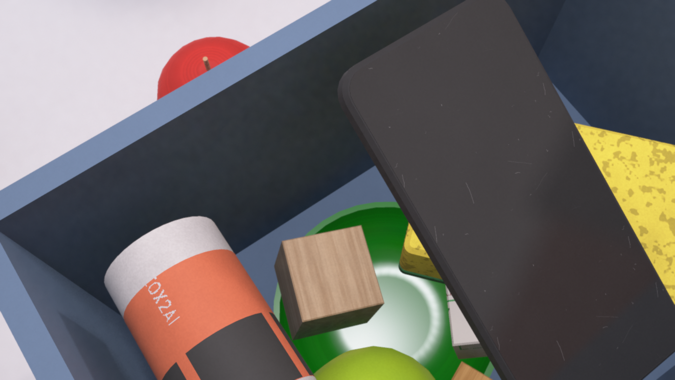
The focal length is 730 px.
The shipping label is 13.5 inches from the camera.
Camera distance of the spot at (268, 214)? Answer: ~15 inches
